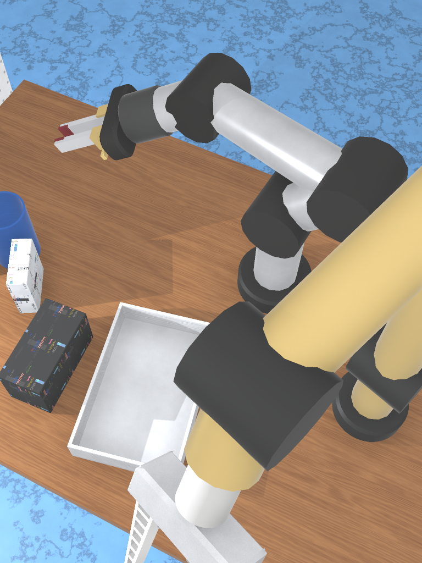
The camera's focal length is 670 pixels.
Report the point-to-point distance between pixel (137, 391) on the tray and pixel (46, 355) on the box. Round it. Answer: Approximately 14 cm.
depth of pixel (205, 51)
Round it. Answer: Approximately 224 cm.
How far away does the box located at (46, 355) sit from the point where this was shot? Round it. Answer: Approximately 87 cm.
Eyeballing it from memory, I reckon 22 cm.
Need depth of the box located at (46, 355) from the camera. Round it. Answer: Approximately 87 cm.
